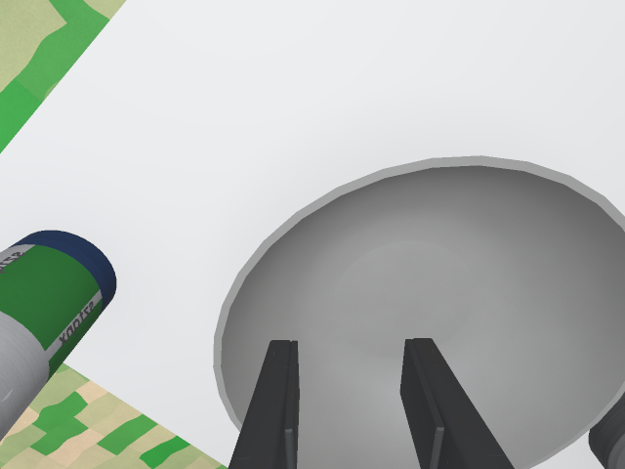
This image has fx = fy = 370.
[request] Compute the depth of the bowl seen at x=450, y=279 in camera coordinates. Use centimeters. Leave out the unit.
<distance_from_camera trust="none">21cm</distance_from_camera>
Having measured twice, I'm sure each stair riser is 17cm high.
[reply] 18.2
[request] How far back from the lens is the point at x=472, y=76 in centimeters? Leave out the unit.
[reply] 14.7
